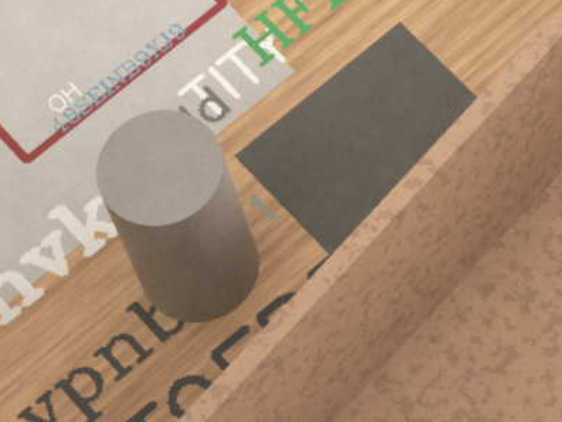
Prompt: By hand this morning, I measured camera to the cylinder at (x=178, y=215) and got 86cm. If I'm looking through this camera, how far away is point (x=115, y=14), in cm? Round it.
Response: 96

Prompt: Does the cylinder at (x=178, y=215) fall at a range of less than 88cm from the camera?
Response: yes

